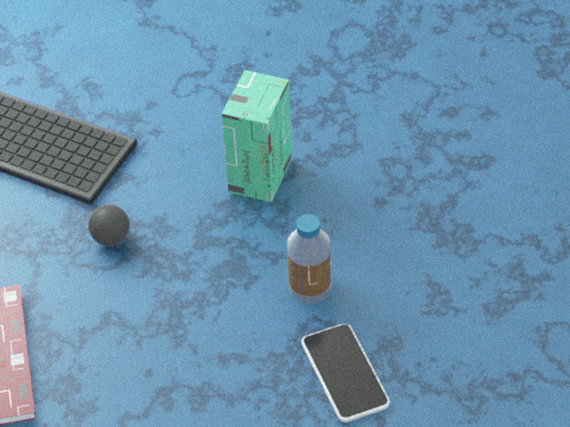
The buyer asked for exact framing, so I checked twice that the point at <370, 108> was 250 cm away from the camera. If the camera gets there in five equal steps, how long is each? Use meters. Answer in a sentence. That would be 0.5 m.
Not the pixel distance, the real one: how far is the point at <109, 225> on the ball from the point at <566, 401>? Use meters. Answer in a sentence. It comes to 0.66 m.
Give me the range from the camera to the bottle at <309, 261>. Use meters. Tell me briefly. Depth: 2.19 m.
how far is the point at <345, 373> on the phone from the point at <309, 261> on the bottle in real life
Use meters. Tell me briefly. Straight line: 0.15 m.
